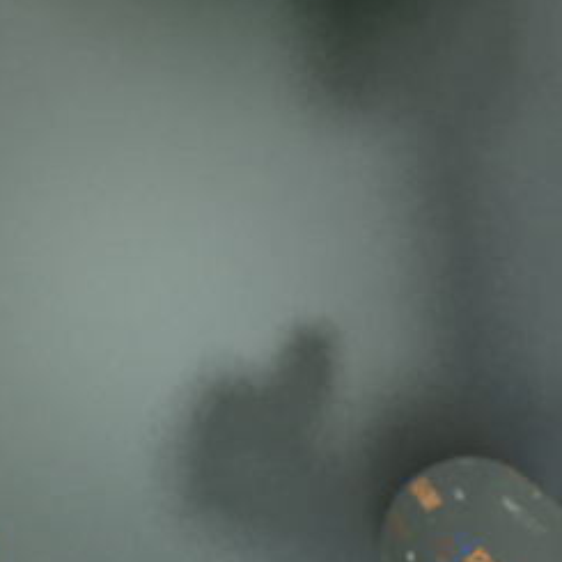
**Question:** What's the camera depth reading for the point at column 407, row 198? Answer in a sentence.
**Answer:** Measured from the camera, the point at column 407, row 198 is 30.6 cm away.

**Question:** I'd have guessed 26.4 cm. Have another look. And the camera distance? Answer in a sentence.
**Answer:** The z-distance from the camera to the point at column 407, row 198 is 30.6 cm.

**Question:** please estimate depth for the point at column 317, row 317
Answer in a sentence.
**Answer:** In camera coordinates, the point at column 317, row 317 has a depth of 30.6 cm.

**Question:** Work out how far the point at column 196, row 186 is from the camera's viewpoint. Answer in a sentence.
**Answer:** The camera sees the point at column 196, row 186 at a depth of 30.1 cm.

